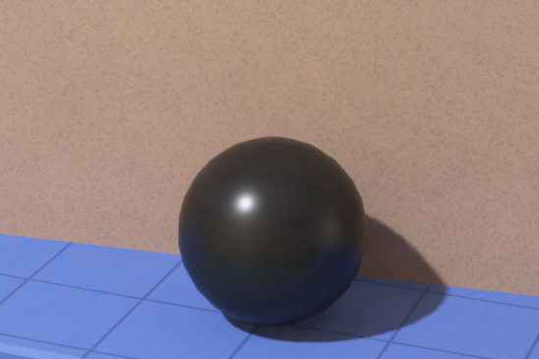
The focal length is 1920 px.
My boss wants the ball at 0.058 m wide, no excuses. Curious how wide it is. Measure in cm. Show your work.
Depth ≈ 56.7 cm
Opposite edges: (178, 231), (367, 231)
Size in pixels = 367 - 178 = 189 px
Physical size = depth · size in pixels / focal length = 56.7 · 189 / 1920 = 5.6 cm
